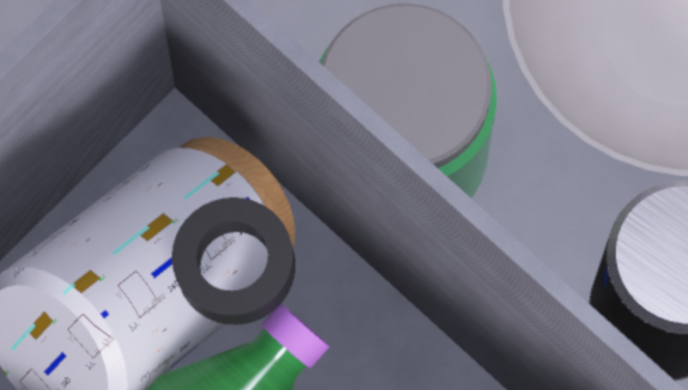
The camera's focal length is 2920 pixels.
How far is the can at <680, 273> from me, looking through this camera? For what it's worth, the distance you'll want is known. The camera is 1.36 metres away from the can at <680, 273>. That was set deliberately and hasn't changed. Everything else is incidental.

1.36 metres.

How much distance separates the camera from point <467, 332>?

1.42 metres.

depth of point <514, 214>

1.48 metres.

